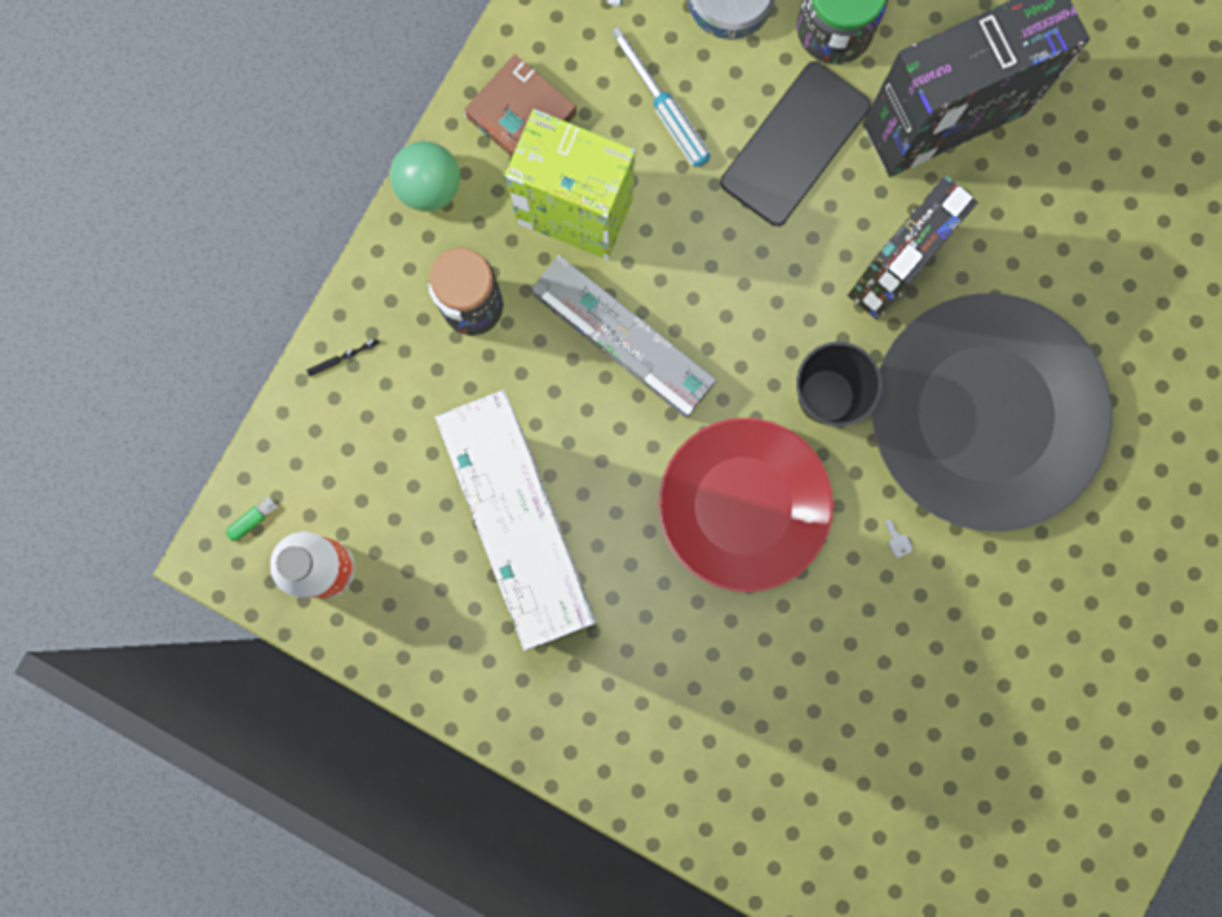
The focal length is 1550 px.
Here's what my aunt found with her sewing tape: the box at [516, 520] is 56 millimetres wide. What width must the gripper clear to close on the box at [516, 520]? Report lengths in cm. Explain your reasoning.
Real size ≈ 5.6 cm (as stated)
There's nothing to calculate: the width is 5.6 cm.
